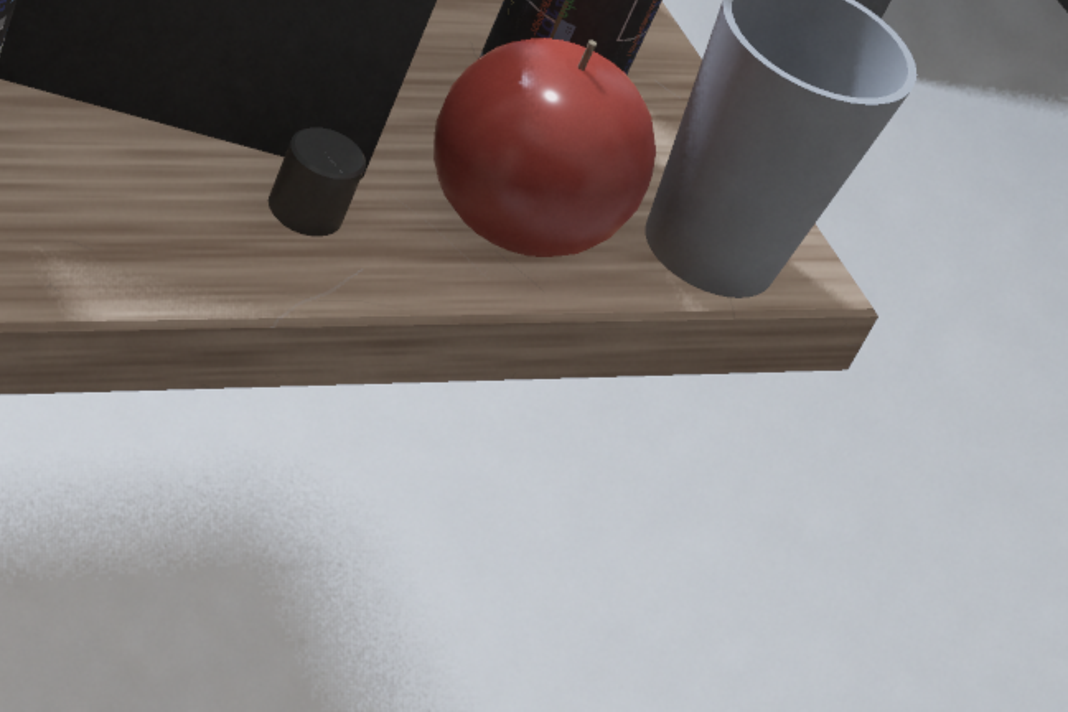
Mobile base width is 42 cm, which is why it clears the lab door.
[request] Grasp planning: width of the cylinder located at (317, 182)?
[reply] 2.4 cm
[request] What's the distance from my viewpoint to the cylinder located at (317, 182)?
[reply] 88.6 cm
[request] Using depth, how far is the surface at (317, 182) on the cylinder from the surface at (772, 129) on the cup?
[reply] 14.4 cm
